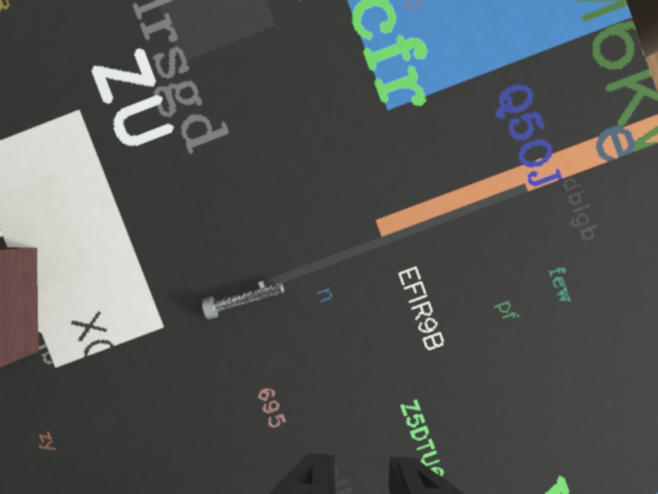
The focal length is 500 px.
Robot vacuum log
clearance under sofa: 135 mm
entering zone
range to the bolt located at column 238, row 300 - 226 mm
